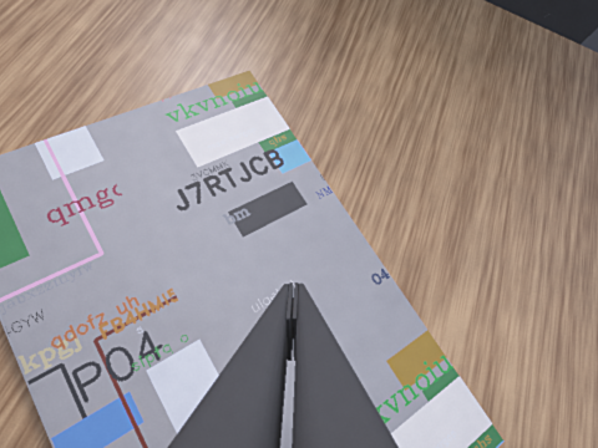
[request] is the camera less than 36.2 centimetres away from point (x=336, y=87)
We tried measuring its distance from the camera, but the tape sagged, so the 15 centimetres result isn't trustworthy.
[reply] yes
